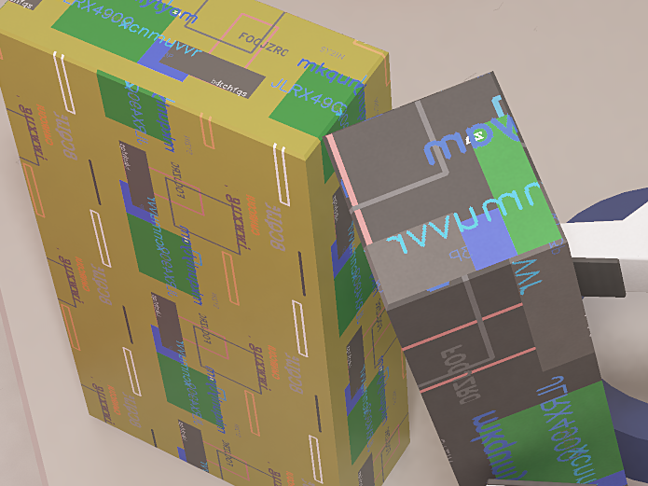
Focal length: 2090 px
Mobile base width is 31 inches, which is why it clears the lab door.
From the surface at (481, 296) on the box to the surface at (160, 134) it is 5.6 inches.
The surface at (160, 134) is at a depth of 20.7 inches.
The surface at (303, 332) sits 22 inches from the camera.
